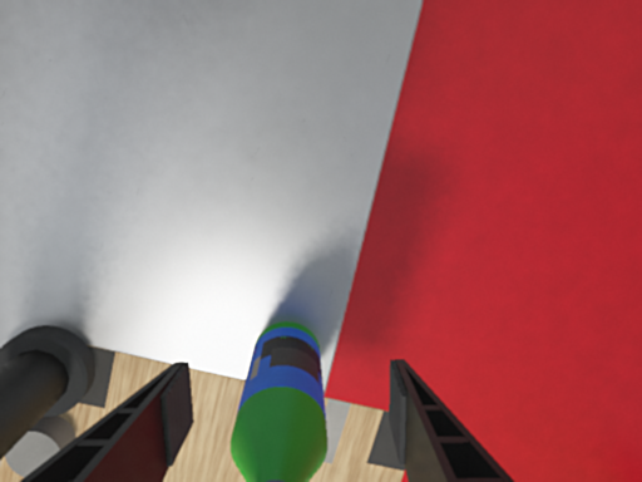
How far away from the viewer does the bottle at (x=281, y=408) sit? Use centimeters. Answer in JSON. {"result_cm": 29.9}
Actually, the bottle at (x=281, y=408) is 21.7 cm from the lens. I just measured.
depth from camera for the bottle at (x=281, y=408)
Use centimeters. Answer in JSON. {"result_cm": 21.7}
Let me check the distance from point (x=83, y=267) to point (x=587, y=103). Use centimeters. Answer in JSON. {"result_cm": 82.7}
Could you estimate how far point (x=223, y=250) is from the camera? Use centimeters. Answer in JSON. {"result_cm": 30.8}
